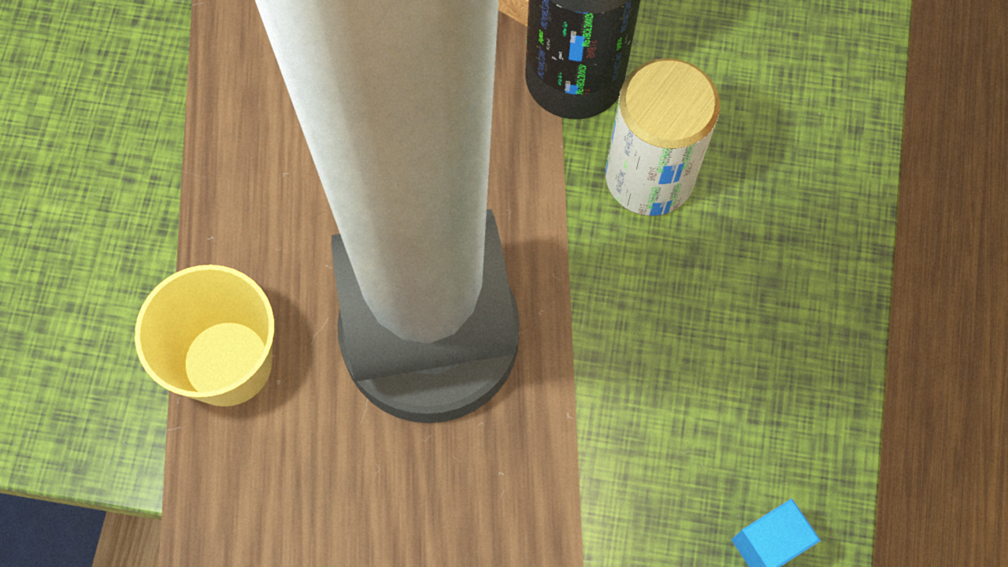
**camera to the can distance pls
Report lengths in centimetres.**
84.4 cm

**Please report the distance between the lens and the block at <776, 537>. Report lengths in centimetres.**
83.5 cm

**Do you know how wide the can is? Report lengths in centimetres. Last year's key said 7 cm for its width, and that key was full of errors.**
6.4 cm

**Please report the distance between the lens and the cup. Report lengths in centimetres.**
91.8 cm

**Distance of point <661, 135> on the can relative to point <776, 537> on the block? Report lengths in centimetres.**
26.8 cm

